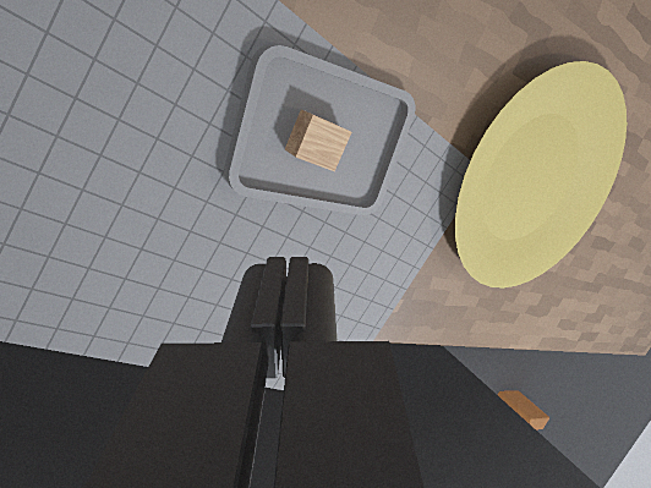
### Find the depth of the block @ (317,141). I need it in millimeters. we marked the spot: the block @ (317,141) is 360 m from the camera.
About 362 mm, going by the photo. Is 360 m a typo?

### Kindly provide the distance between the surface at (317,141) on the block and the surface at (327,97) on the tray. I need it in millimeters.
41 mm

